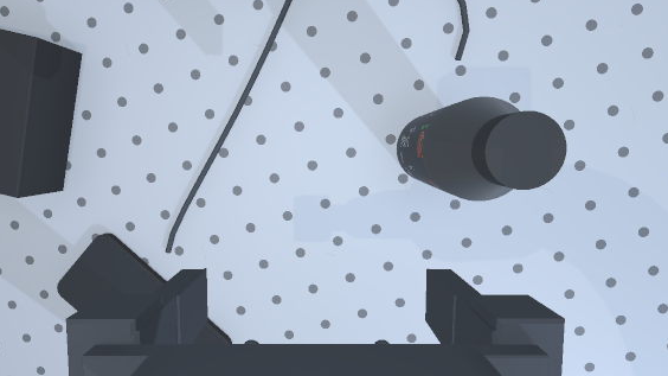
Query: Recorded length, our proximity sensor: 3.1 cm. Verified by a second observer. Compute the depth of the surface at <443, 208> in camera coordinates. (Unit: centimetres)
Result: 26 cm
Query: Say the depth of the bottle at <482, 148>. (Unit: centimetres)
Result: 13 cm
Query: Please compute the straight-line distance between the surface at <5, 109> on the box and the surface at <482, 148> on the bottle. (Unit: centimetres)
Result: 30 cm
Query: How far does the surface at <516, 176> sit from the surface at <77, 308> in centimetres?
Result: 33 cm
